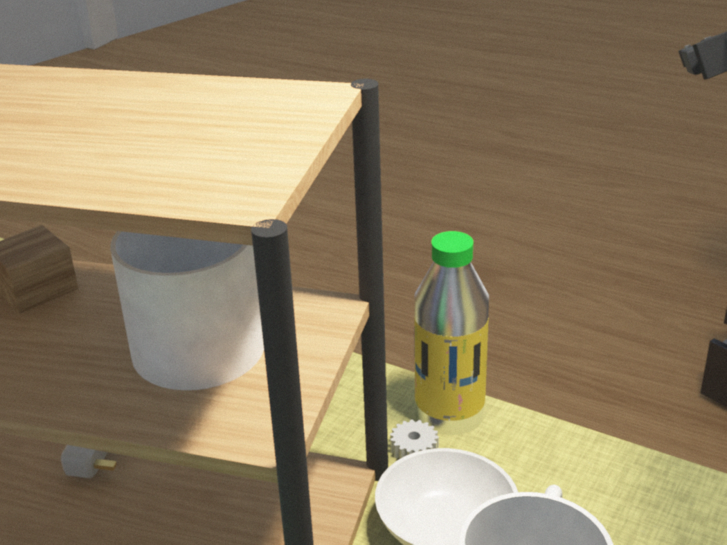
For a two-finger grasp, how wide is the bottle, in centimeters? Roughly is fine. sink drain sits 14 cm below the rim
5
